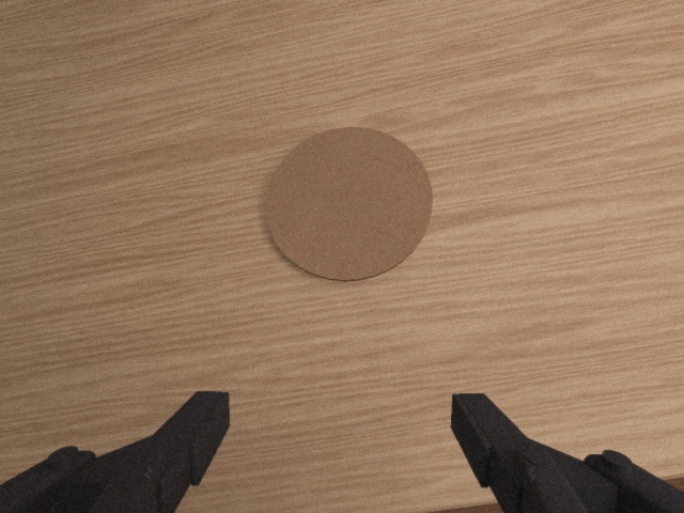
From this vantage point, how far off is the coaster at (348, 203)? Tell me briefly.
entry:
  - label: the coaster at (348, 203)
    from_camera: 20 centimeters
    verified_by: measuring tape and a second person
That's 20 centimeters.

